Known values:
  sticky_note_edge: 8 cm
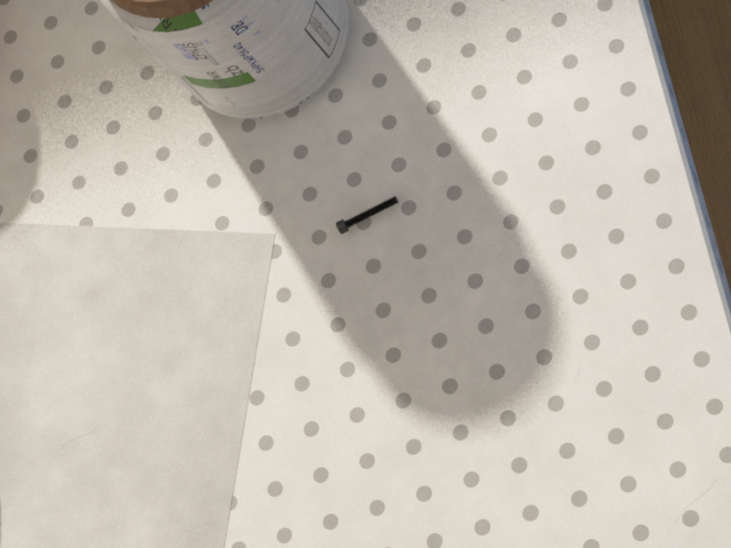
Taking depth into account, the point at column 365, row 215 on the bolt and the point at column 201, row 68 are 10 cm apart.
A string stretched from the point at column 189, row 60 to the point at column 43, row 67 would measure 14 cm.
